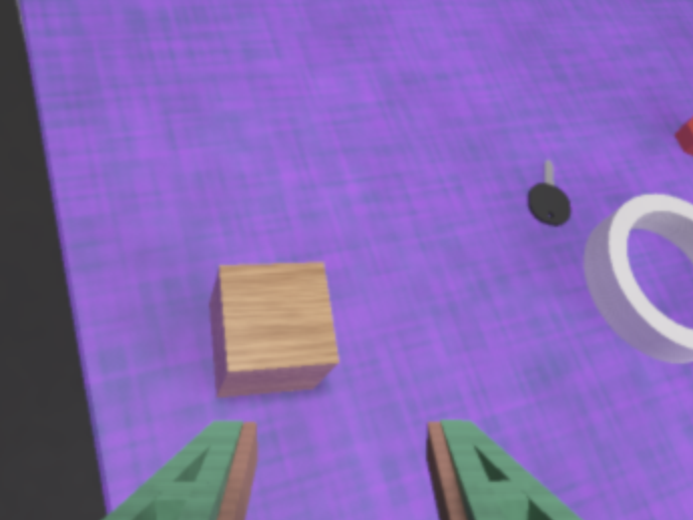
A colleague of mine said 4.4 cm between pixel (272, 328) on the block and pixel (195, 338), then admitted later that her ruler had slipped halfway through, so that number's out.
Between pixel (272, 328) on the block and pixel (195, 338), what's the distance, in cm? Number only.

5.4

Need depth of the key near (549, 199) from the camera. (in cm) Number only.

38.9

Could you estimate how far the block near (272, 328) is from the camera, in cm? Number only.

26.1

